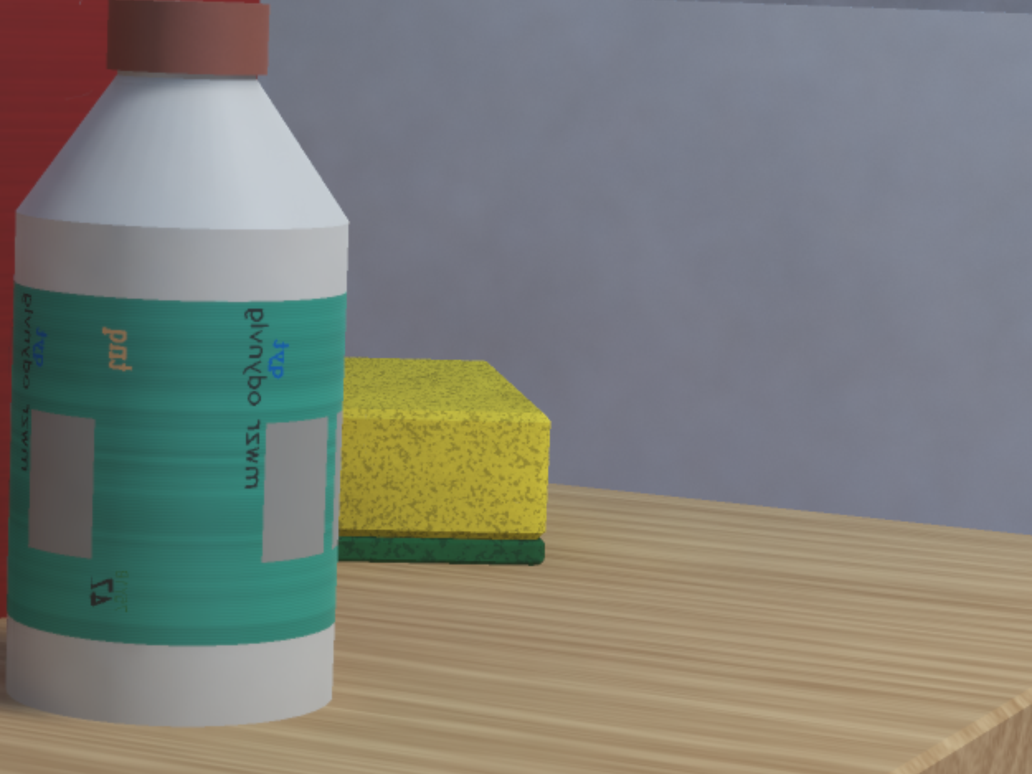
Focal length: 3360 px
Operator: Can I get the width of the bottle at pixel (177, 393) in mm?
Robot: The bottle at pixel (177, 393) measures 61mm across.
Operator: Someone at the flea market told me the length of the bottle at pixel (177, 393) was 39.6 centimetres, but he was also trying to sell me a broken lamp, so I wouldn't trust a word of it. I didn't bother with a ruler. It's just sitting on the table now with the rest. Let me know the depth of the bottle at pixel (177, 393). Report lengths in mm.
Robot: Relative to the camera, the bottle at pixel (177, 393) sits at a depth of 603mm.
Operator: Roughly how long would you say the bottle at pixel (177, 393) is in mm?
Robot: The longest visible dimension of the bottle at pixel (177, 393) is 132mm.
